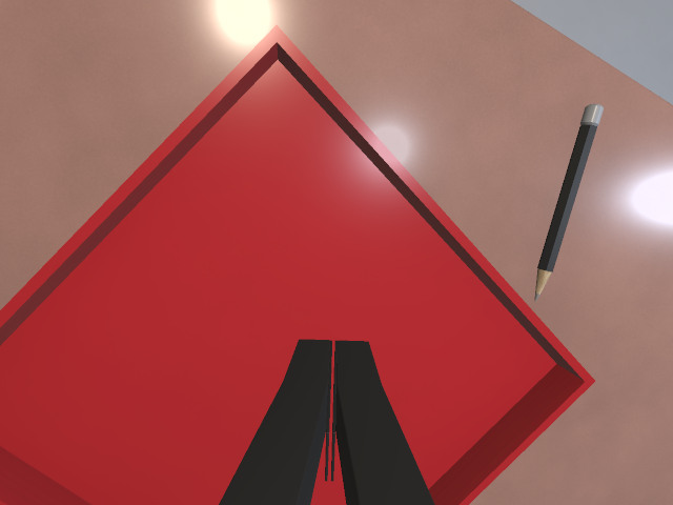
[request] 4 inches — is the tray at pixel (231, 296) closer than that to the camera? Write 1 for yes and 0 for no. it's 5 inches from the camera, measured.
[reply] 0
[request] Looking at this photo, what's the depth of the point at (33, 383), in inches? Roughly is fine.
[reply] 5 inches
